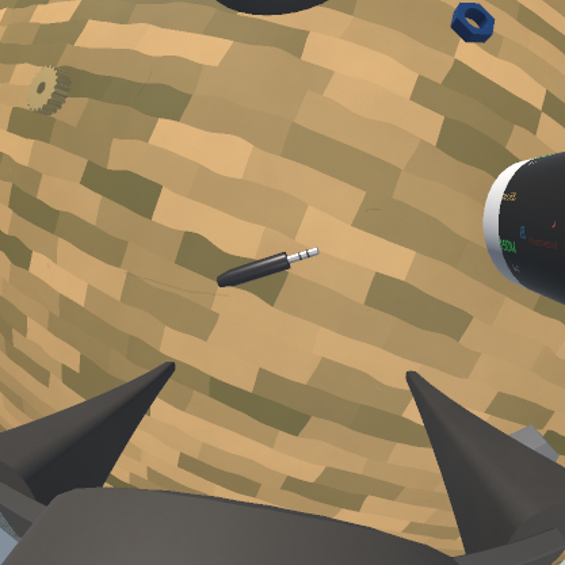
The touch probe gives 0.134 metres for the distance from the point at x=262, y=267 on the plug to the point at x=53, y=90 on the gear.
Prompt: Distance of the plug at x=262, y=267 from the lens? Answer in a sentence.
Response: The camera sees the plug at x=262, y=267 at a depth of 0.121 metres.

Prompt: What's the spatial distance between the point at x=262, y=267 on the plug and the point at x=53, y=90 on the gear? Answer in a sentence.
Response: The direct distance between the point at x=262, y=267 on the plug and the point at x=53, y=90 on the gear works out to 0.134 metres.

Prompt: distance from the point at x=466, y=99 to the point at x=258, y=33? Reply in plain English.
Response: Straight-line distance, the point at x=466, y=99 to the point at x=258, y=33: 0.089 metres.

